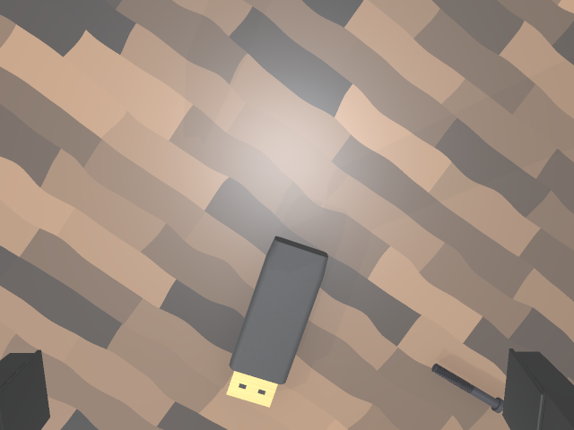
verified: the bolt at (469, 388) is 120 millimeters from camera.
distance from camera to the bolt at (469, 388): 120 millimeters
